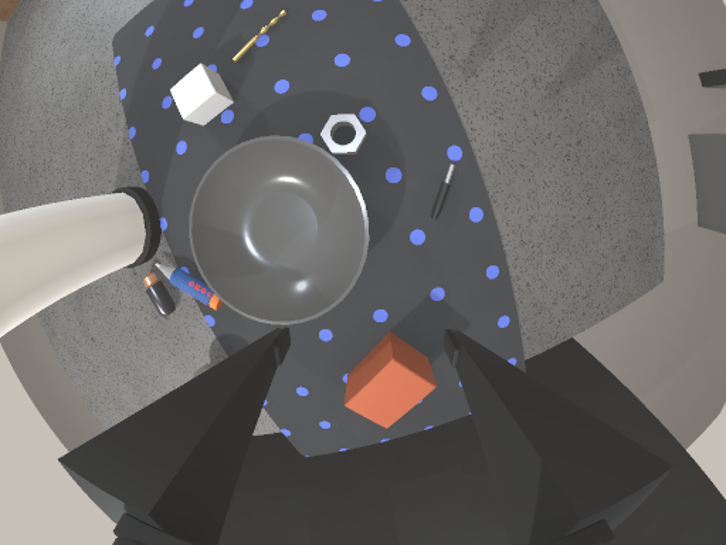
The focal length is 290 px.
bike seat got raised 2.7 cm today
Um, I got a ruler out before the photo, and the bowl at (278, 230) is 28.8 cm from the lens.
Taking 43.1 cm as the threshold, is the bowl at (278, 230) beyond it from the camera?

no

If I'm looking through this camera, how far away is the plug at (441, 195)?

roughly 26.9 cm

